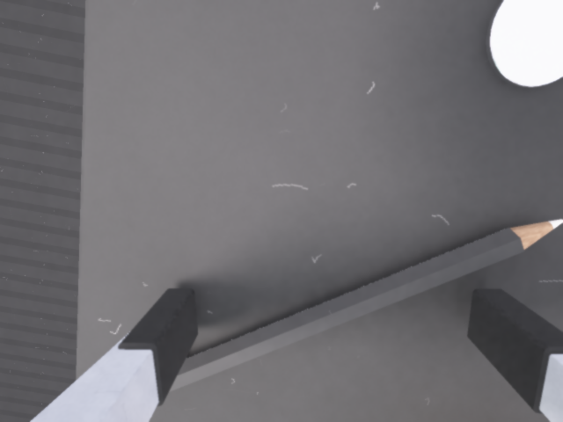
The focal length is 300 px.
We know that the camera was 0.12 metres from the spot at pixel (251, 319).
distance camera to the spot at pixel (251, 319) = 0.12 metres
